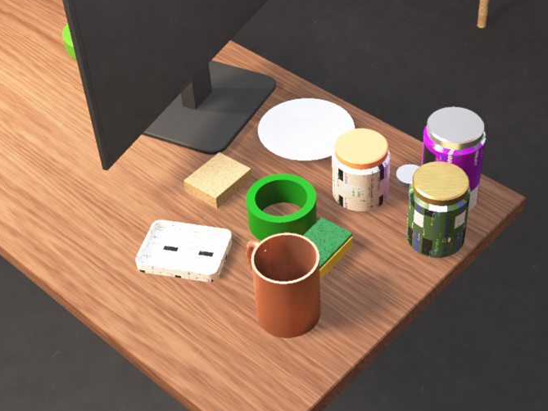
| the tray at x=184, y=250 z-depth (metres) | 1.34 |
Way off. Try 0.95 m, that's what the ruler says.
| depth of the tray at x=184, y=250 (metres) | 0.95 |
